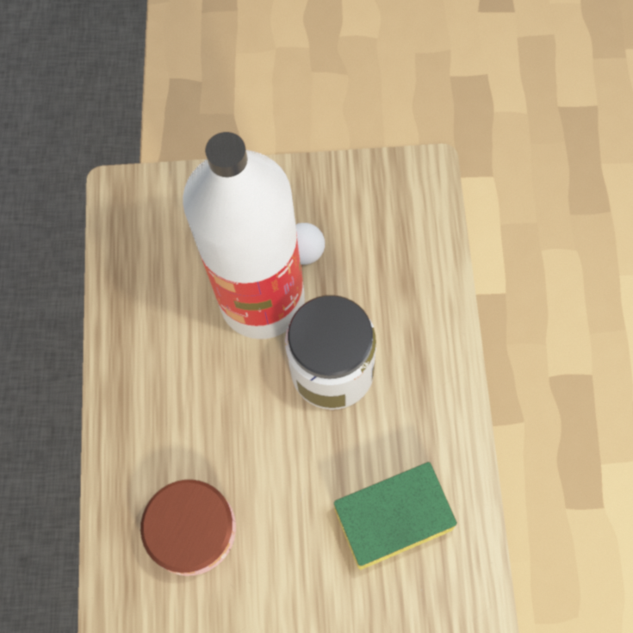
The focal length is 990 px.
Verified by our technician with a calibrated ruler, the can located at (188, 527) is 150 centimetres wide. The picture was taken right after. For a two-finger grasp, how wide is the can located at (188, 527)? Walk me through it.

150 centimetres can't be right, so I'll go by the picture.
Depth ≈ 90.5 cm
Endpoints: (154, 561), (221, 494)
Size in pixels = √((221 − 154)² + (561 − 494)²) = 95 px
Actual size = depth × size in pixels / focal length = 90.5 × 95 / 990 = 8.7 cm
